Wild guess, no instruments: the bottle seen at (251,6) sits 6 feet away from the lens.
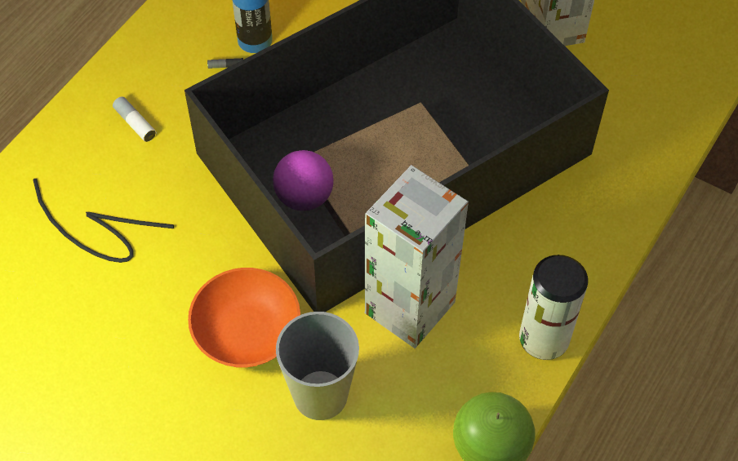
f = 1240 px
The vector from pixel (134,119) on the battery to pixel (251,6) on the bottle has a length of 0.6 feet.
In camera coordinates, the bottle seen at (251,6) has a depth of 4.8 feet.
